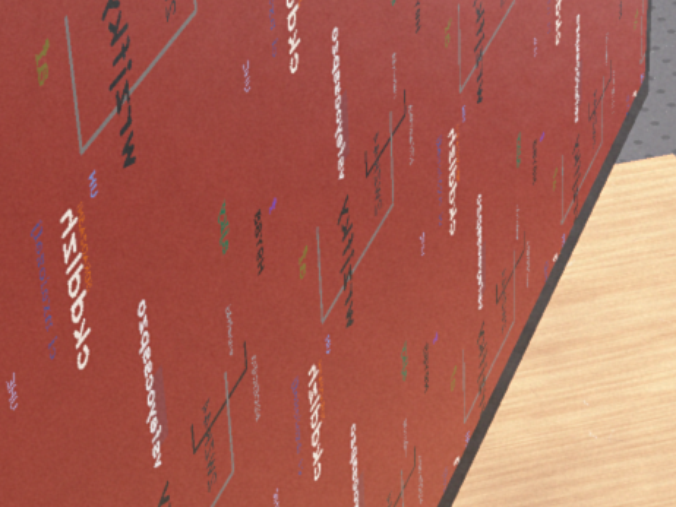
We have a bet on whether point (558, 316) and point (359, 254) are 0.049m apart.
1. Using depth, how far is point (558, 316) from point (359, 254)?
0.452m
